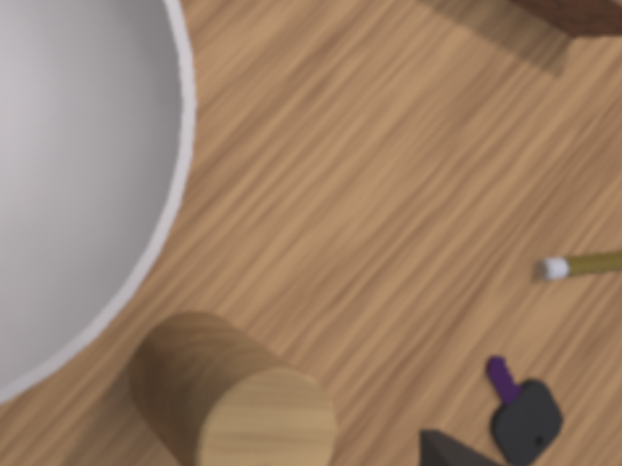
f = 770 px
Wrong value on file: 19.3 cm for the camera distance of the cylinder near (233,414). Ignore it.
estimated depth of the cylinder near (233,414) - 16.5 cm.
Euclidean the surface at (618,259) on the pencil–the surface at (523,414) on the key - 6.4 cm.
